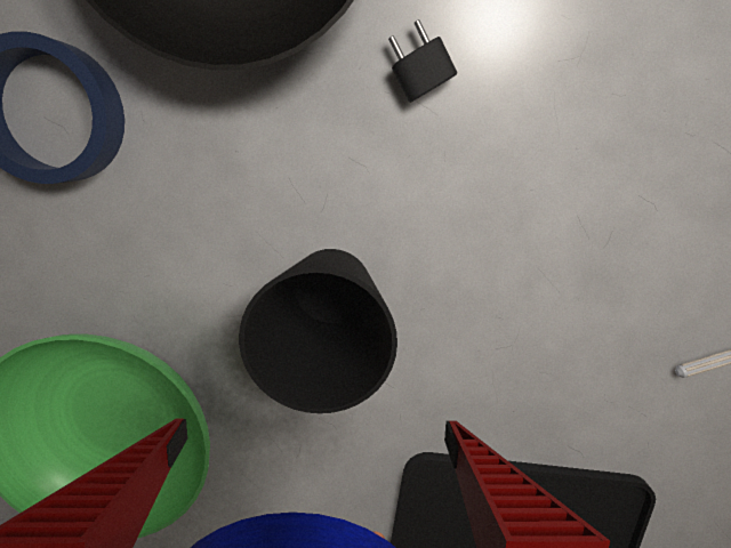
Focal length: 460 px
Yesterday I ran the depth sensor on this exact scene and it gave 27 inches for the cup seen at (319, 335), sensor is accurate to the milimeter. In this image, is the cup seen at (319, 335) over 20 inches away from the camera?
yep
